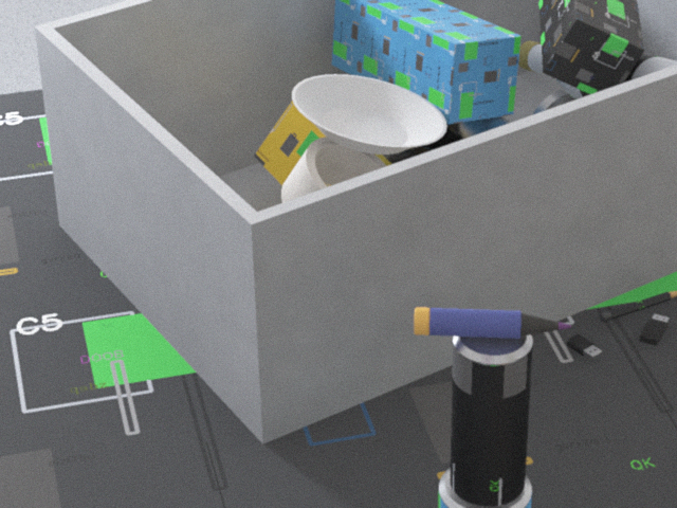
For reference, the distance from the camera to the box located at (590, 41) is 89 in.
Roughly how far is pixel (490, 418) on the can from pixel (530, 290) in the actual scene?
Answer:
Straight line: 22 in.
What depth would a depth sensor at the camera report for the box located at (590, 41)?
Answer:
The answer is 89 in.
